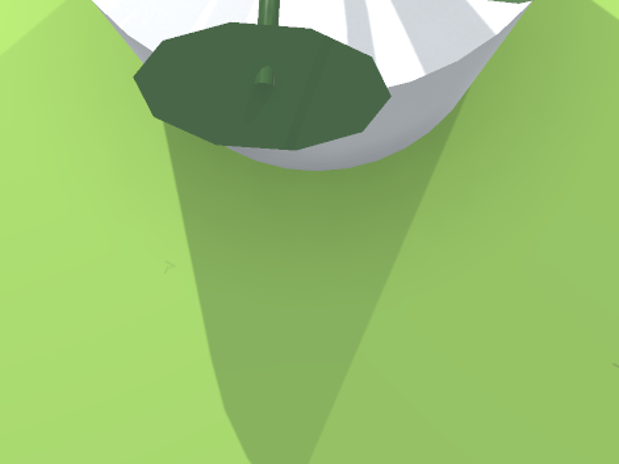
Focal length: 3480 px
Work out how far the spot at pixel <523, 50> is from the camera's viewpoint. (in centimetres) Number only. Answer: 95.8
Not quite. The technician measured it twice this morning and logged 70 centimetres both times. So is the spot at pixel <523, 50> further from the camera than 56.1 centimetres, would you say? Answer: Yep
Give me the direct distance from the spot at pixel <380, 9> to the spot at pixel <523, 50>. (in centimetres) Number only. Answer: 9.8
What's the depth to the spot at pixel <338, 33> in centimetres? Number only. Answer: 60.6
